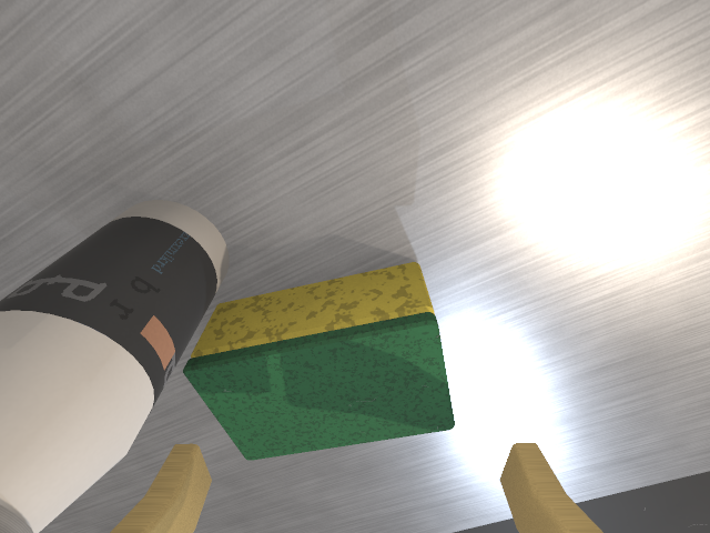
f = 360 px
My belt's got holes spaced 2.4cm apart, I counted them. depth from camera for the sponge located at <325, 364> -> Around 11.9cm.
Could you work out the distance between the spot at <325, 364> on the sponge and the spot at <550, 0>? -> Around 12.5cm.
